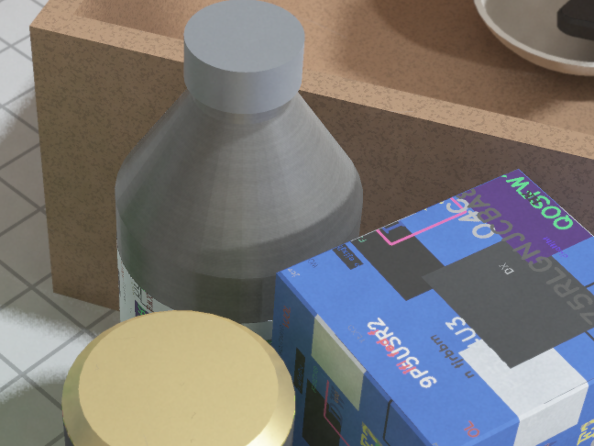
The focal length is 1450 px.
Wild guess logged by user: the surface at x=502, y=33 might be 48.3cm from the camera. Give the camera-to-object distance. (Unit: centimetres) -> 61.3cm
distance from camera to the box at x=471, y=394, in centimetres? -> 33.1cm
